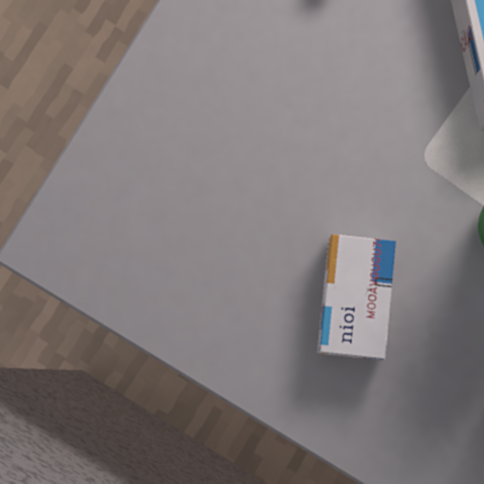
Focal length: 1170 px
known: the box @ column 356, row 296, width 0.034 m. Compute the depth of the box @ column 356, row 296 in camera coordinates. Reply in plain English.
The camera sees the box @ column 356, row 296 at a depth of 0.587 m.
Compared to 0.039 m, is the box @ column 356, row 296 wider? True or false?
False.
